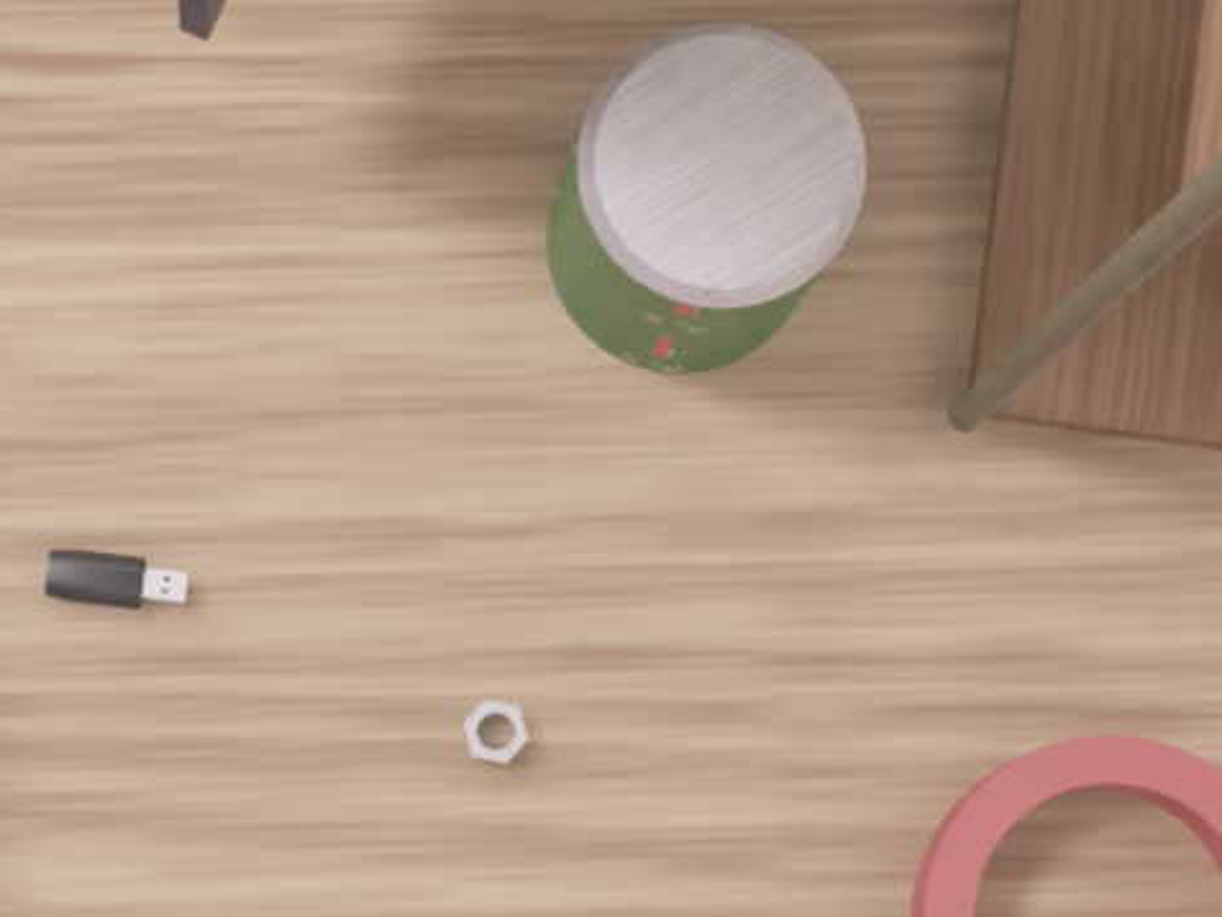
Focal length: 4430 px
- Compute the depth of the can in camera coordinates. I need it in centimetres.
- about 113 cm
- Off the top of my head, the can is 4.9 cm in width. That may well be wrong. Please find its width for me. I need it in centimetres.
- about 7.1 cm
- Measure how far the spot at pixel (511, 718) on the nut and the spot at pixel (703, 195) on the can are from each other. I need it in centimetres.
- about 16.6 cm
